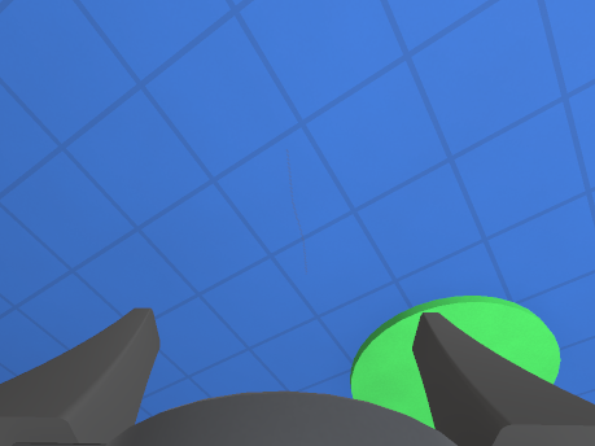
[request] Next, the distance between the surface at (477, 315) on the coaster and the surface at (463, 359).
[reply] 59 mm
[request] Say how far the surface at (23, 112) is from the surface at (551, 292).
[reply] 193 mm
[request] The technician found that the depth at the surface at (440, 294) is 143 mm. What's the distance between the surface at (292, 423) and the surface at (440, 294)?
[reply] 111 mm
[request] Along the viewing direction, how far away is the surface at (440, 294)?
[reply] 143 mm
